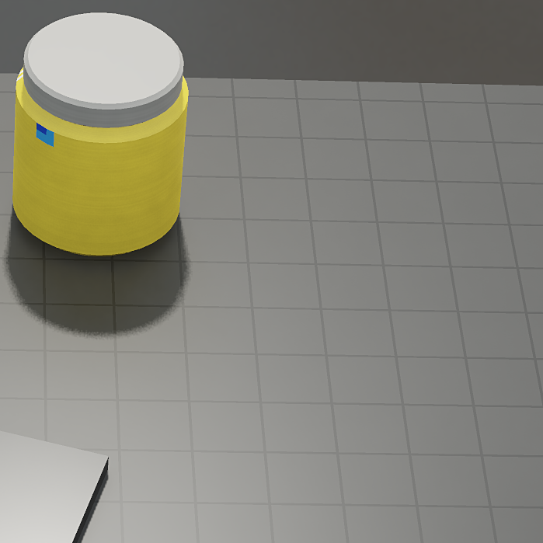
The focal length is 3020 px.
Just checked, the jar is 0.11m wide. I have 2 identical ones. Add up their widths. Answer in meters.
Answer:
That comes to 0.22m.
